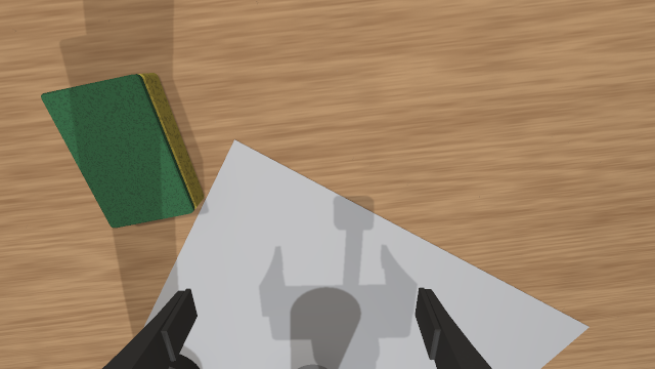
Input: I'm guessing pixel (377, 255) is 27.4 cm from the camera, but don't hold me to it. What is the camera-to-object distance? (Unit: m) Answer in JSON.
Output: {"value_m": 0.307}
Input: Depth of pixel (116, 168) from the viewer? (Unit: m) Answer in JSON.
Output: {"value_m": 0.231}
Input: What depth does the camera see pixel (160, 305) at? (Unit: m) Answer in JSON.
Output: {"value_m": 0.32}
